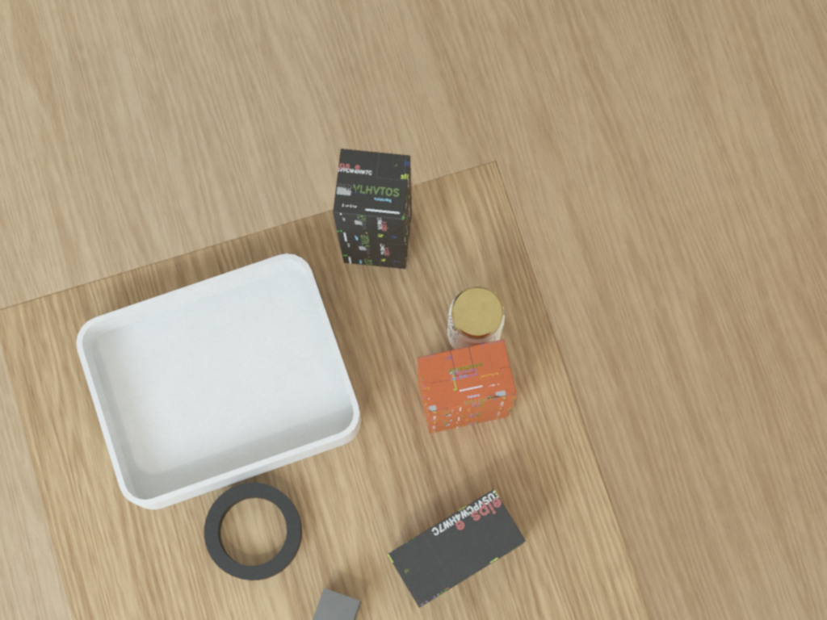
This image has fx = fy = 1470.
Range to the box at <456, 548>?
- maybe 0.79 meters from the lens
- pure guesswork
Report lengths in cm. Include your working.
Physical size ≈ 6.4 cm
Edges: (440, 522), (472, 574)
Apparent size = √((472 − 440)² + (574 − 522)²) = 61 px
Depth = focal length × physical size ÷ apparent size = 1470 × 6.4 ÷ 61 = 154.2 cm
